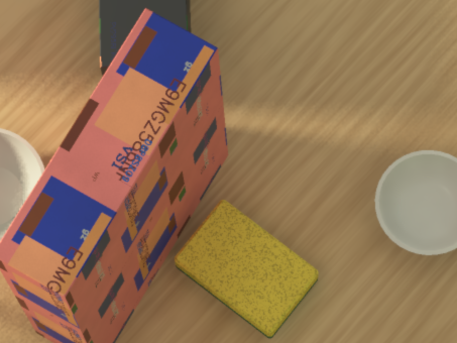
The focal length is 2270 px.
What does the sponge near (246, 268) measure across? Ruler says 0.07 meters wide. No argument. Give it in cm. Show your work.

Real span ~ 7.0 cm (as stated)
Answer: 7.0 cm
